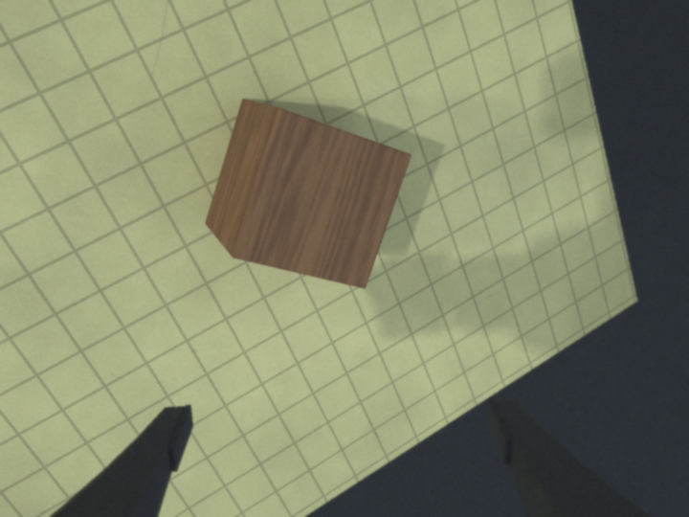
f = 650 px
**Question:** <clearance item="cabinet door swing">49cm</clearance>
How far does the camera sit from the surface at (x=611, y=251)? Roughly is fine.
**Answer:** Close to 35cm.

